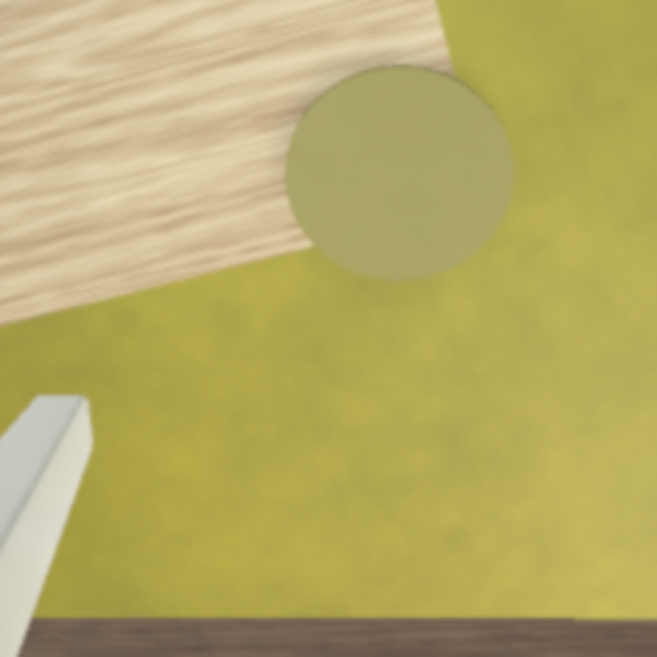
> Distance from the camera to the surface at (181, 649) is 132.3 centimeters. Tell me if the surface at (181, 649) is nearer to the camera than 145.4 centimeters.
yes
